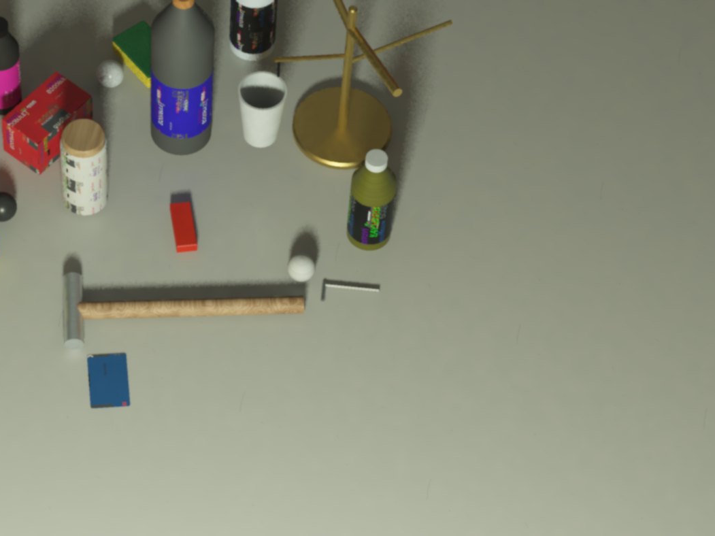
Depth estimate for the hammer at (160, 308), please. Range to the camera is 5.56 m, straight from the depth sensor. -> In camera coordinates, the hammer at (160, 308) has a depth of 5.56 m.
